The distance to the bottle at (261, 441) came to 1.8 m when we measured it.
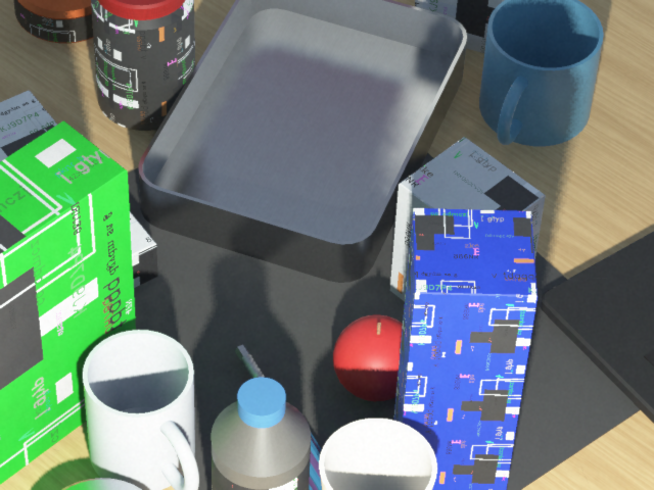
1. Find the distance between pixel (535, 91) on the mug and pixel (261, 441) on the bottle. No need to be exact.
0.6 m
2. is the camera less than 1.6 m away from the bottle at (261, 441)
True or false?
false
